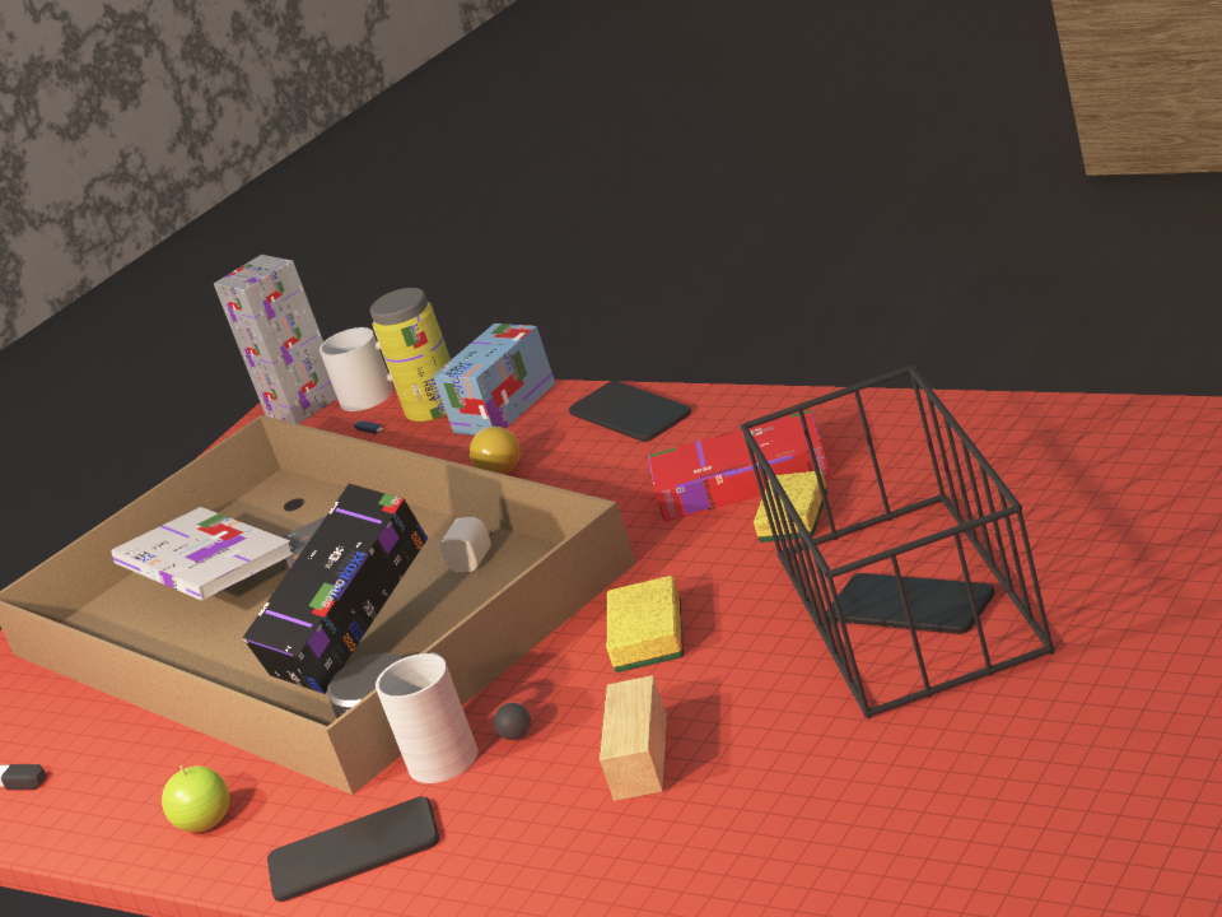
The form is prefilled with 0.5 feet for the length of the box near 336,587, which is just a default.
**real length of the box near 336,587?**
It measures roughly 0.7 feet.

